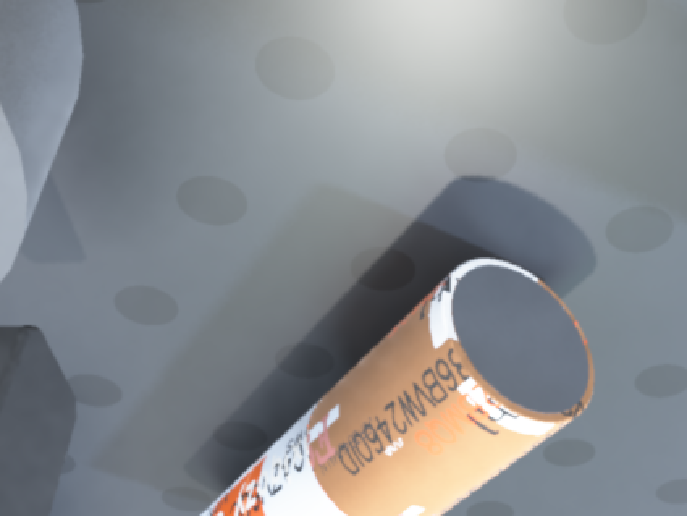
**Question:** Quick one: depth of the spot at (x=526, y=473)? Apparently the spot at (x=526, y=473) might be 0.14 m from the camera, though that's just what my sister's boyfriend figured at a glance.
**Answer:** 0.156 m

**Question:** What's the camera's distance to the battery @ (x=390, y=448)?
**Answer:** 0.118 m

